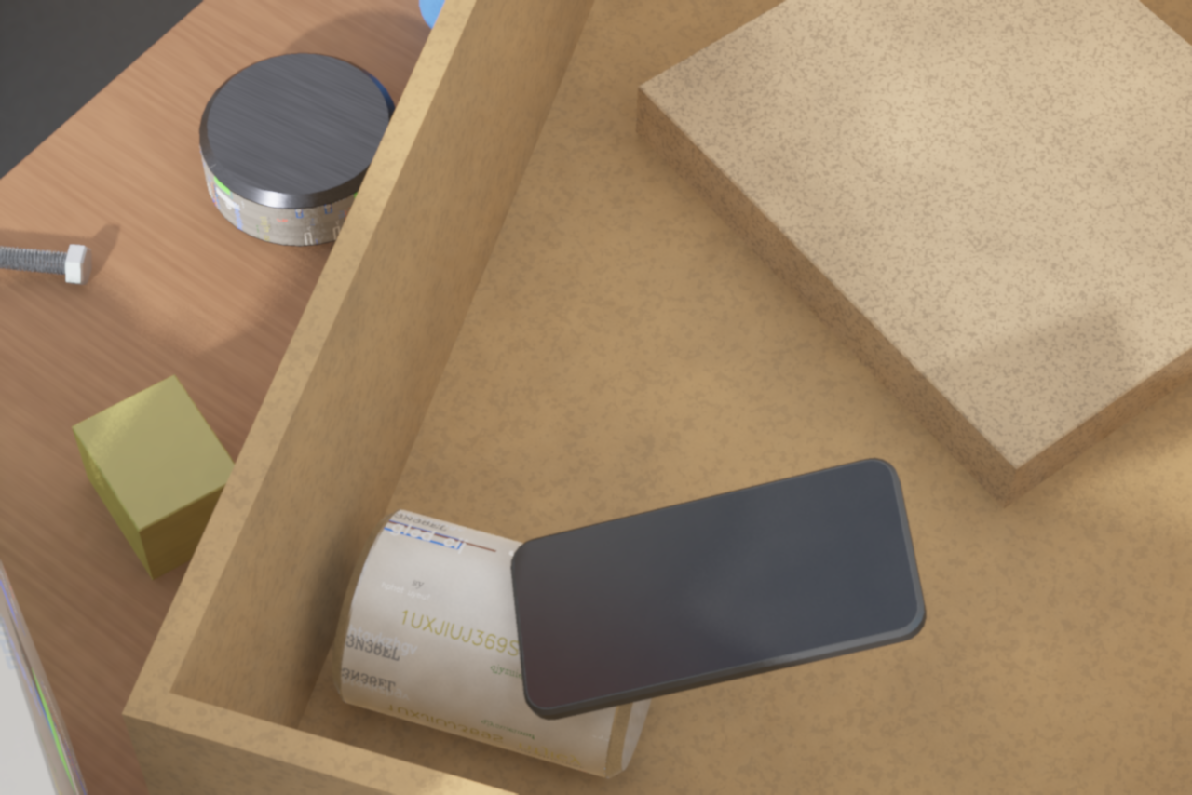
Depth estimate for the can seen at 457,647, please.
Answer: The camera depth at the can seen at 457,647 is 85.9 centimetres.
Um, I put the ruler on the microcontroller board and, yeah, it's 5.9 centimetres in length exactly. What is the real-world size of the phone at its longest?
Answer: The longest visible dimension of the phone is 14.1 centimetres.
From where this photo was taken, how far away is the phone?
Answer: In camera coordinates, the phone has a depth of 83.4 centimetres.
